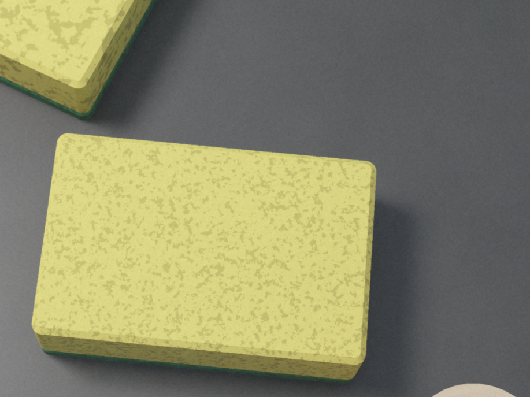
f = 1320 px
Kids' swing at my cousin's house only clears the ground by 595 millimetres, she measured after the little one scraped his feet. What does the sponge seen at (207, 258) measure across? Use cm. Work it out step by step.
Depth: about 45.8 cm
Edge pixels: (196, 368), (216, 147)
Apparent span = sqrt((216 - 196)^2 + (368 - 147)^2) = 222 px
True span = depth * apparent span / focal length = 45.8 * 222 / 1320 = 7.7 cm
